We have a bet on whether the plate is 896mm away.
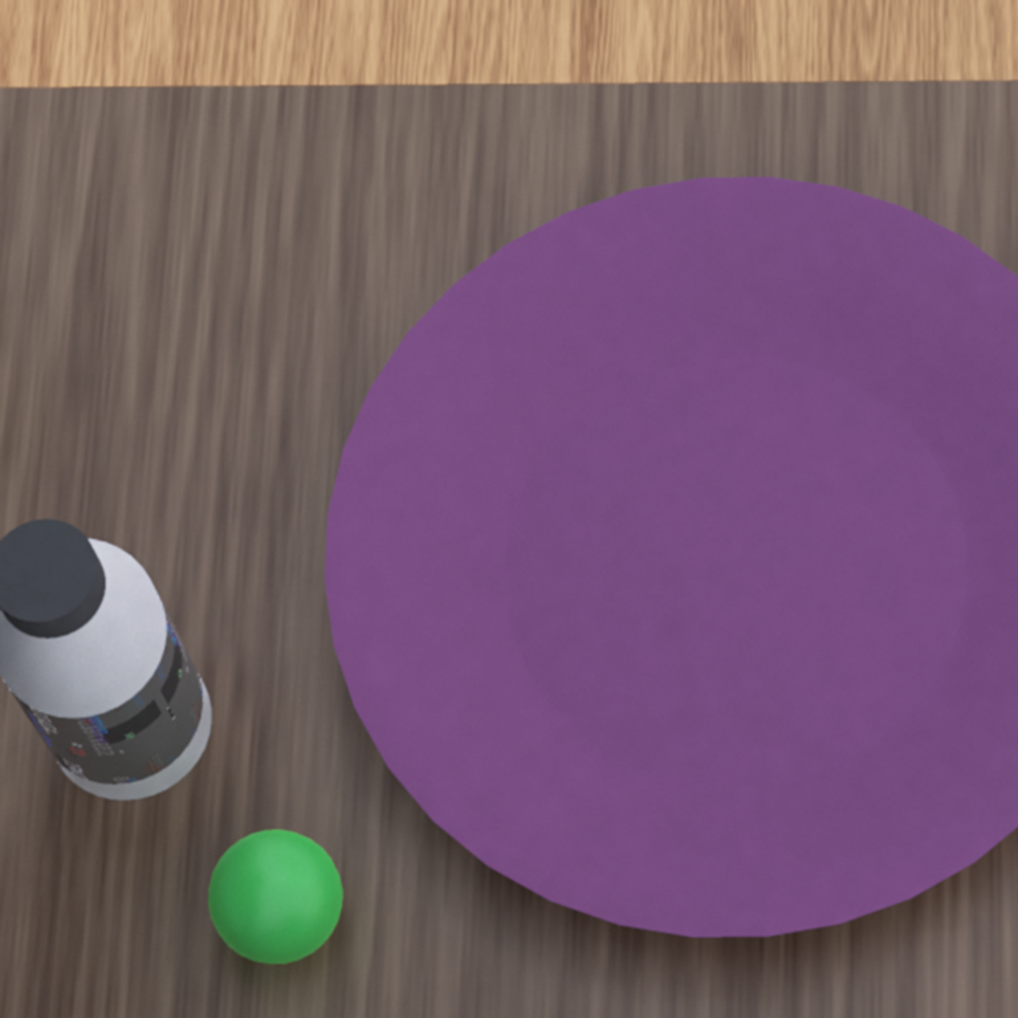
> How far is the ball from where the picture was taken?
The scene depth at the ball is 1079mm.
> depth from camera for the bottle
Measured from the camera, the bottle is 1046mm away.
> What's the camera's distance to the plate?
The z-distance from the camera to the plate is 1147mm.
